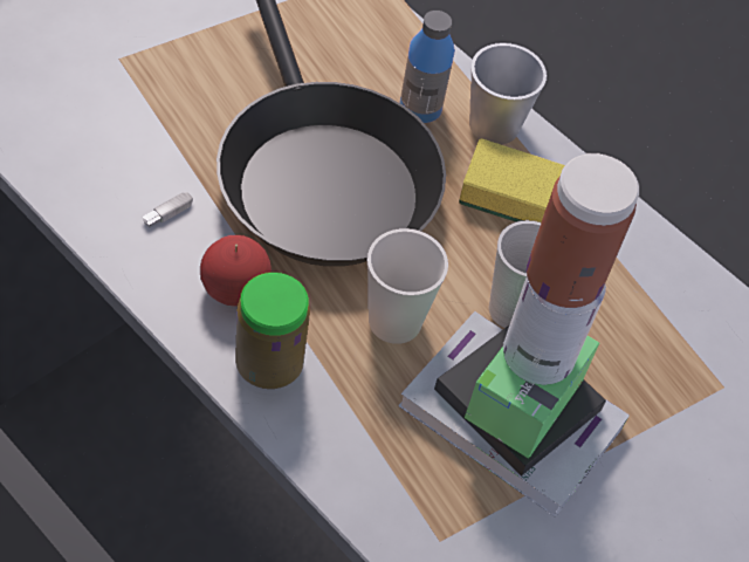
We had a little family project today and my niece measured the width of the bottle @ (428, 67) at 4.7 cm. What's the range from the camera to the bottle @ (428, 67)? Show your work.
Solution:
Physical size ~ 4.7 cm (given)
Edges: (407, 61), (450, 70)
Apparent size = sqrt((450 - 407)**2 + (70 - 61)**2) = 44 px
Focal length ~ 1370 px
Distance from the camera = focal length * physical size / apparent size = 1370 * 4.7 / 44 = 146.3 cm
